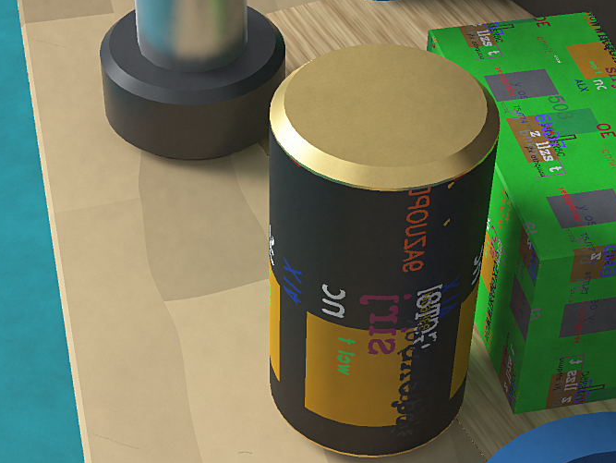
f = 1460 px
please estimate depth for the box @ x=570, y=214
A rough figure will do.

Approx. 18 inches

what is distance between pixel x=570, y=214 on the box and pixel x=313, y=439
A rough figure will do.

Approx. 4 inches

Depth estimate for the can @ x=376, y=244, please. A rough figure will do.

Approx. 16 inches

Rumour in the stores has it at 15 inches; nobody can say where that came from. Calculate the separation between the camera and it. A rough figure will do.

Approx. 16 inches

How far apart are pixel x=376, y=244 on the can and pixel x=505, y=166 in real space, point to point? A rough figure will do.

Approx. 3 inches

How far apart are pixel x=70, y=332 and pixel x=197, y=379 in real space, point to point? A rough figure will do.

Approx. 2 inches

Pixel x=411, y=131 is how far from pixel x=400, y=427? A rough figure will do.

Approx. 4 inches

